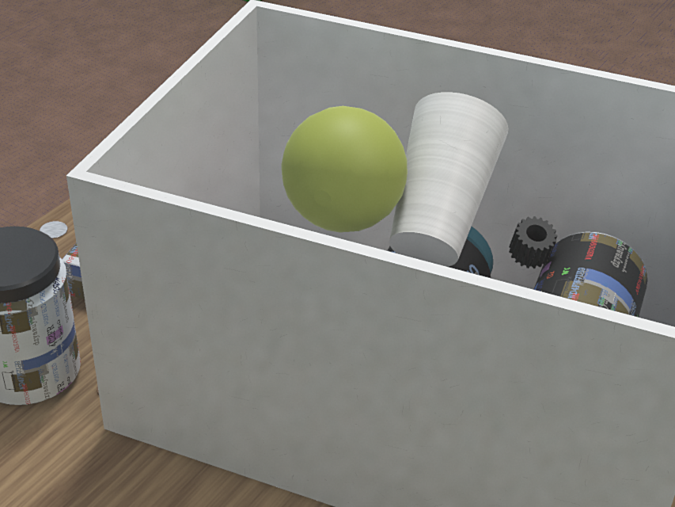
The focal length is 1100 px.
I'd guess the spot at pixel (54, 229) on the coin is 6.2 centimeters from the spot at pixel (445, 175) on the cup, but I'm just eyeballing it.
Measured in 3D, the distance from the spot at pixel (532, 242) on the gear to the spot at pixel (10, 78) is 243.9 centimeters.
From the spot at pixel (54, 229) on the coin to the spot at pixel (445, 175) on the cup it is 41.5 centimeters.
